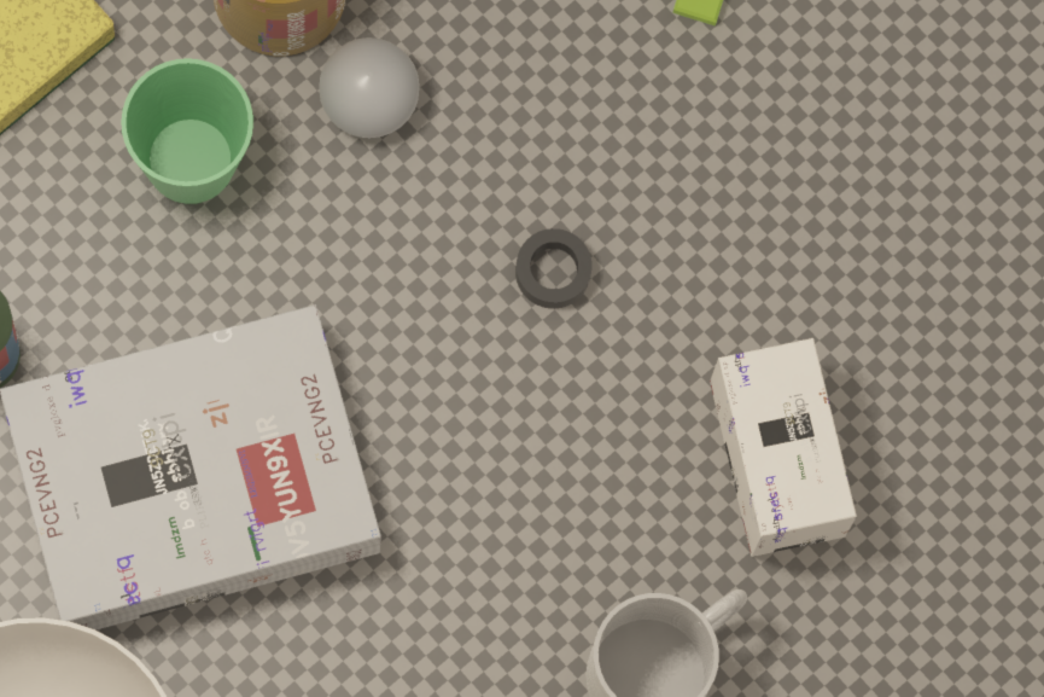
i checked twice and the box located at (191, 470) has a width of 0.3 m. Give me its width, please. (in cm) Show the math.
True size ≈ 30.0 cm (given)
So the width is 30.0 cm.
